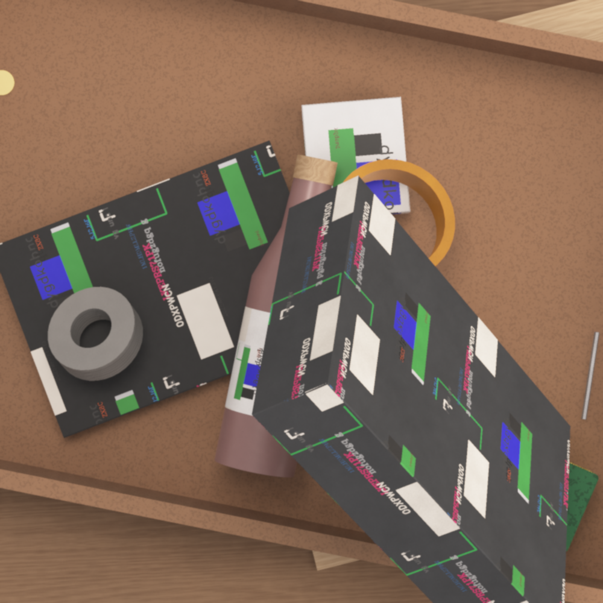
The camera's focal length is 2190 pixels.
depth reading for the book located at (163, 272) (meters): 1.64
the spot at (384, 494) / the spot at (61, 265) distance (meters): 0.38
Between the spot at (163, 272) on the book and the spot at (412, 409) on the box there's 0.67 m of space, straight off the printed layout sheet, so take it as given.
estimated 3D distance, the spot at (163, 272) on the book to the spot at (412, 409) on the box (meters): 0.67
